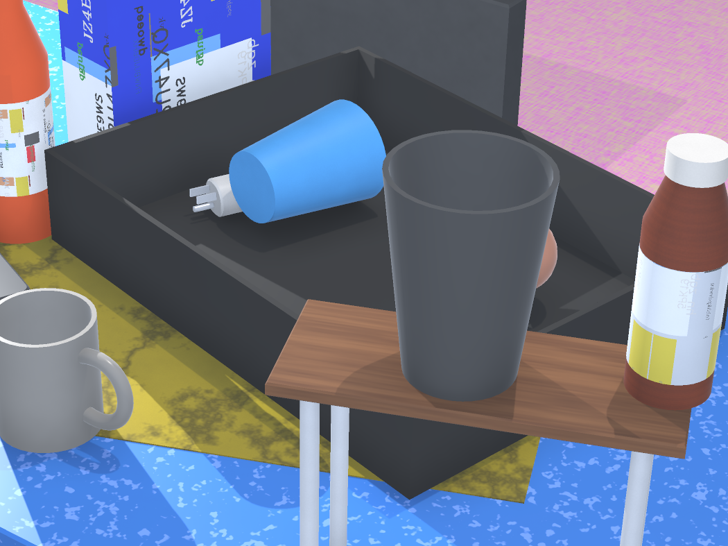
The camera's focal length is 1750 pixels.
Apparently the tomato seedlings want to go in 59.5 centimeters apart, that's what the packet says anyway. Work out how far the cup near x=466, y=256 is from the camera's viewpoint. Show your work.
Actual span ≈ 7.2 cm
Endpoints: (392, 272), (542, 257)
Span in the image = sqrt((542 - 392)^2 + (272 - 257)^2) = 151 px
Depth = focal length * actual span / span in the image = 1750 * 7.2 / 151 = 83.4 cm
